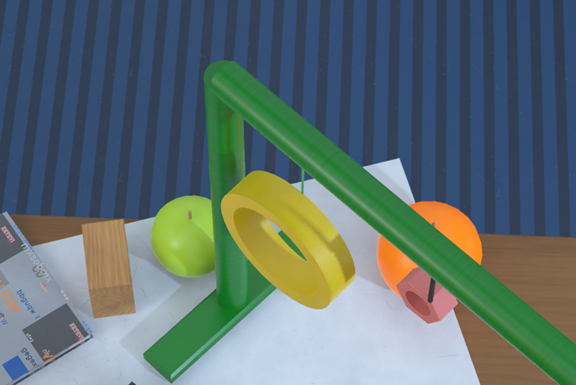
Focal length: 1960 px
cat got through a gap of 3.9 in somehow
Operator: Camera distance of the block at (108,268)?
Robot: 57.3 in
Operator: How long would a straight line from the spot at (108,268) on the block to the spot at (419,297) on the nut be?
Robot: 12 in
